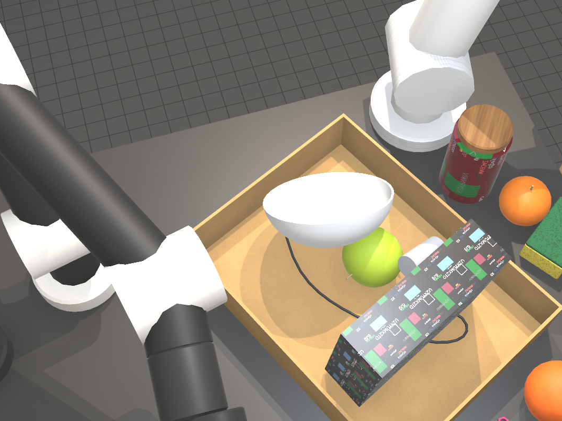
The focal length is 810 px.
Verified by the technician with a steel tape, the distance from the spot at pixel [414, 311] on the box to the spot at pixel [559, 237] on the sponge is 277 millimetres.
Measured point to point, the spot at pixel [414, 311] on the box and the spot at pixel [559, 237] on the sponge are 277 millimetres apart.
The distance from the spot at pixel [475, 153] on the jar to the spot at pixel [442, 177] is 100 millimetres.
